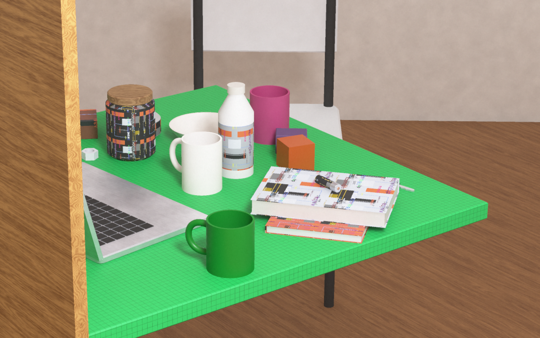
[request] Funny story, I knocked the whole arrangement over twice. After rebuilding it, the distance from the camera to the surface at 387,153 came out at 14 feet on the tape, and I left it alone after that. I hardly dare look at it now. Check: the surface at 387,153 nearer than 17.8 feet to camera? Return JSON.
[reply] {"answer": true}
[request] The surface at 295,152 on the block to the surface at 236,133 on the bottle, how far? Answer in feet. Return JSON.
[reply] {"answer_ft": 0.3}
